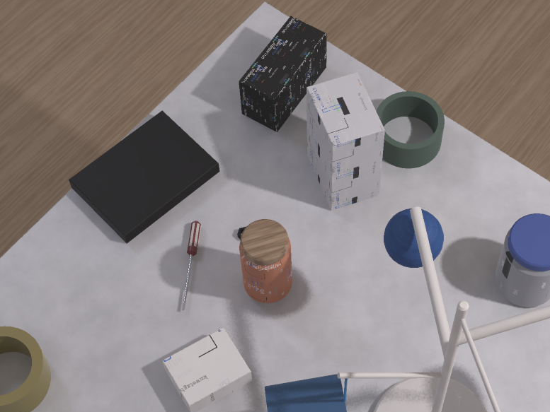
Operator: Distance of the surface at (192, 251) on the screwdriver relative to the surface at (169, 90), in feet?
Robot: 3.8 ft.
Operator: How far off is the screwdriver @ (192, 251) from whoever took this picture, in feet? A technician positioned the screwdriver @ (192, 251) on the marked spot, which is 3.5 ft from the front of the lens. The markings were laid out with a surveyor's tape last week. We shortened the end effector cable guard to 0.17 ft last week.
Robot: 3.5 ft.
